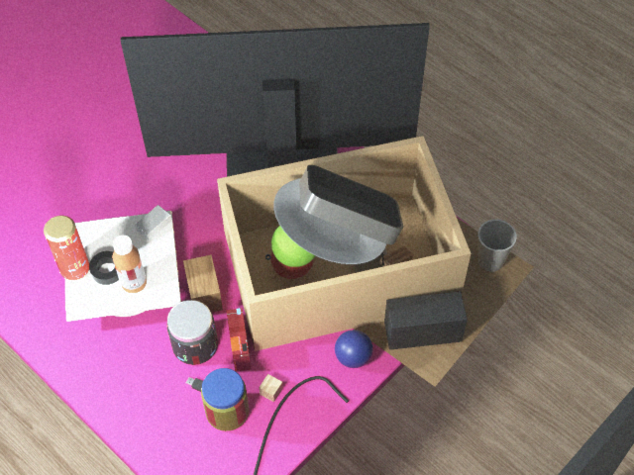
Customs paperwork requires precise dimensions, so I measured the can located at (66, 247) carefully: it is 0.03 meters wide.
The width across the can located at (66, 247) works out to 0.03 meters.
